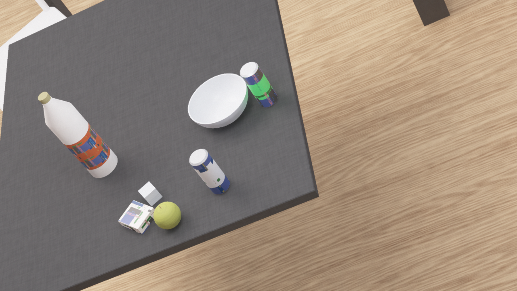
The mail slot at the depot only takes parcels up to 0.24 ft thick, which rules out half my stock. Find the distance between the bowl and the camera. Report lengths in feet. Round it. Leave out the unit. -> 9
